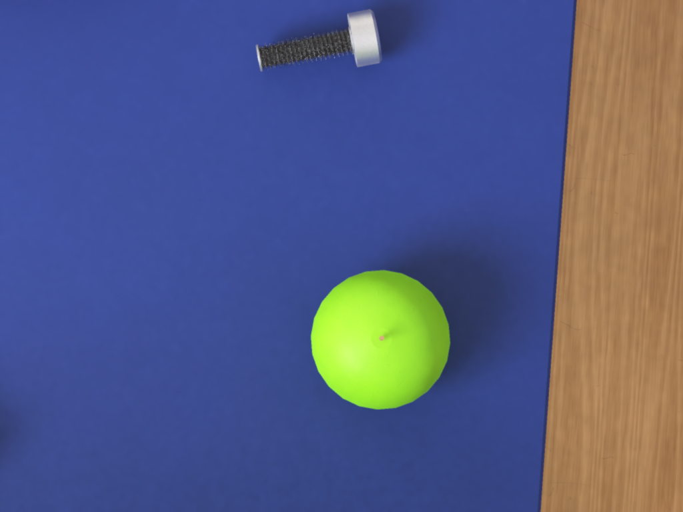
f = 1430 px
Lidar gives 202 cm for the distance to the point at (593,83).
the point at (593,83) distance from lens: 202 cm
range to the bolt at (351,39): 106 cm
